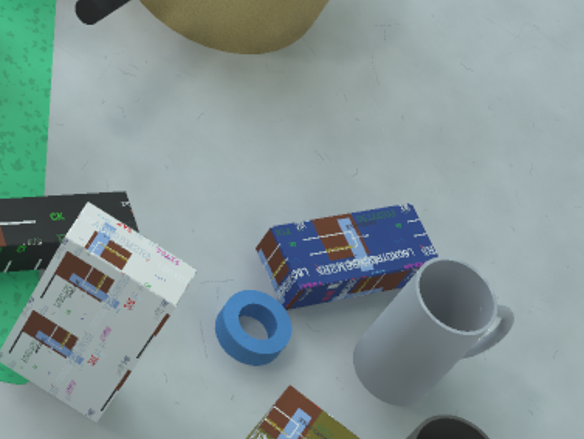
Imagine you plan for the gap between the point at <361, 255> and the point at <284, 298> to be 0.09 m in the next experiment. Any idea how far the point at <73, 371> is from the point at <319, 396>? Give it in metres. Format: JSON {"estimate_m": 0.22}
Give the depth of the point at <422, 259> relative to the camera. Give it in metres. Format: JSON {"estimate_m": 1.61}
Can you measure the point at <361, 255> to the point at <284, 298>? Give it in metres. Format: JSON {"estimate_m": 0.07}
